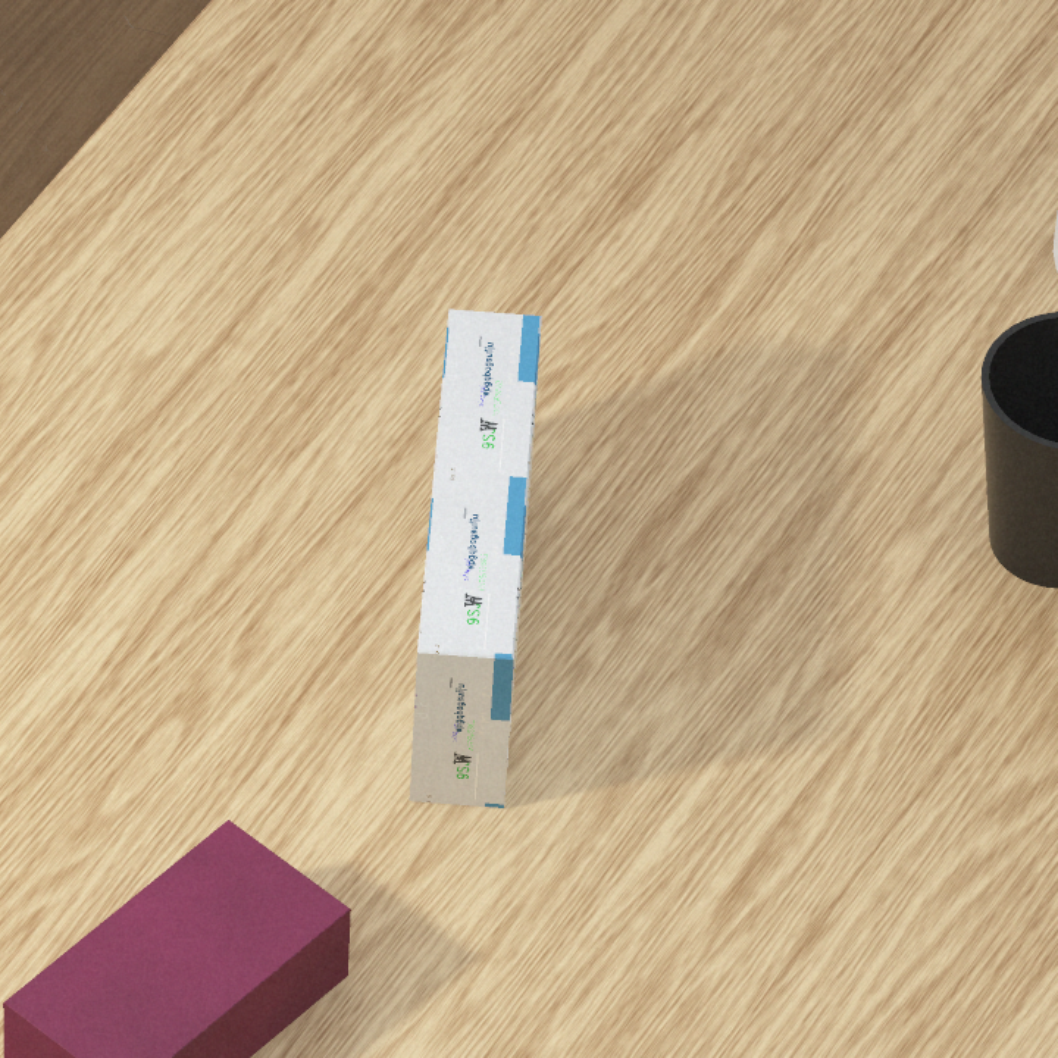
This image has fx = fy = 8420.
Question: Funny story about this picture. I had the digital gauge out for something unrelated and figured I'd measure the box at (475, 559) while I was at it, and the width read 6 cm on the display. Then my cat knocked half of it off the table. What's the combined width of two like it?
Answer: 12 cm

